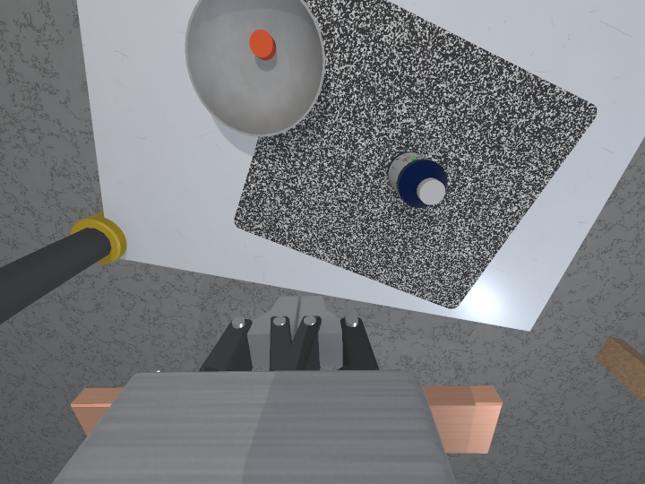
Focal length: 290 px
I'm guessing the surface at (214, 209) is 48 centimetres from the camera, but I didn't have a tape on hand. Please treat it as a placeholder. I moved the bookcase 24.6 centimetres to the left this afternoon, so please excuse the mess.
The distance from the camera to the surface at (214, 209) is 51.8 centimetres.
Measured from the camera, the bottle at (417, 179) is 36.6 centimetres away.
